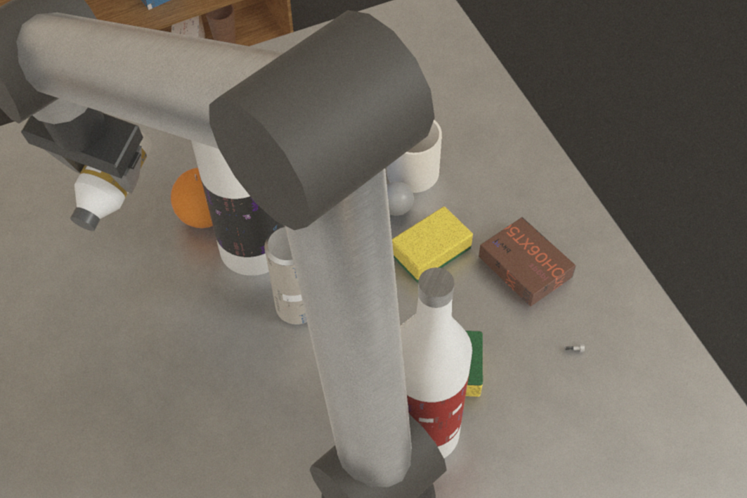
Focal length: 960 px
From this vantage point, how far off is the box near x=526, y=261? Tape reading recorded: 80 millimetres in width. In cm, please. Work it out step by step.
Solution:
True size = 8.0 cm, as given
Edges: (498, 232), (555, 288)
Size in the image = sqrt((555 - 498)^2 + (288 - 232)^2) = 80 px
Distance from the camera = focal length * true size / size in the image = 960 * 8.0 / 80 = 96.0 cm
